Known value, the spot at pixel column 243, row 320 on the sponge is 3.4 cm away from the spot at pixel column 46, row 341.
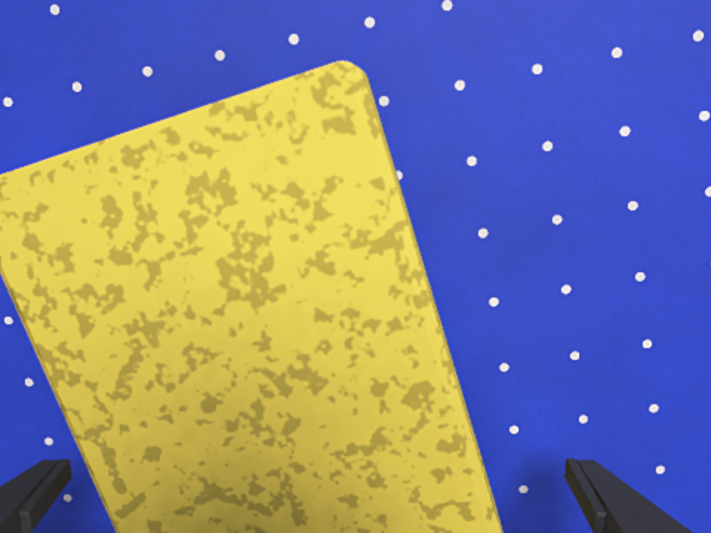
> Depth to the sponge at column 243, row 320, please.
11.5 cm
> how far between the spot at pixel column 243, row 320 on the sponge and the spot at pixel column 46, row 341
3.4 cm
